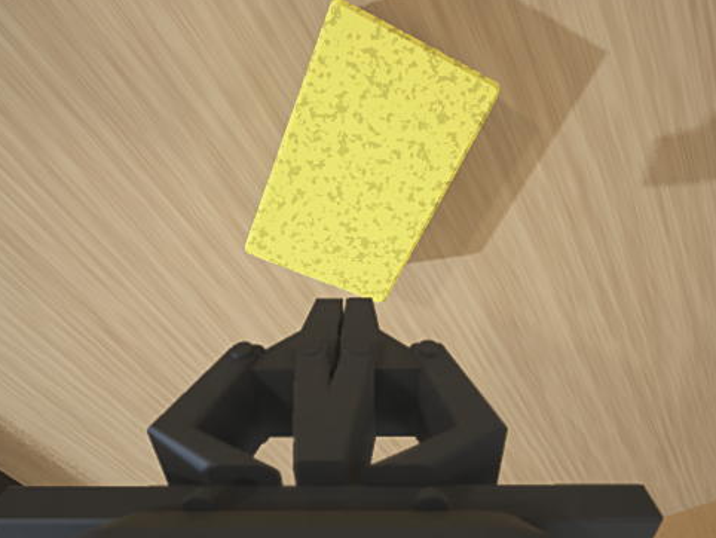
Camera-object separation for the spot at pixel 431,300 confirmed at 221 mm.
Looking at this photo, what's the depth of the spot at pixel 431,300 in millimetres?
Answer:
221 mm
